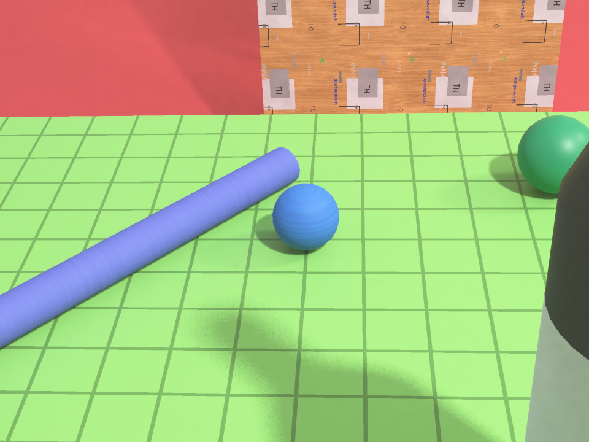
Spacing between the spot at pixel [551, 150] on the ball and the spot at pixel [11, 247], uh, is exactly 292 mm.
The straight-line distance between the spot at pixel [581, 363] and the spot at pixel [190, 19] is 2275 mm.
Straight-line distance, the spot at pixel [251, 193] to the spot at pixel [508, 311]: 154 mm.
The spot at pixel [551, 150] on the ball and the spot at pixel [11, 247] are 292 mm apart.
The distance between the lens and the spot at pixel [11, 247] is 516 mm.
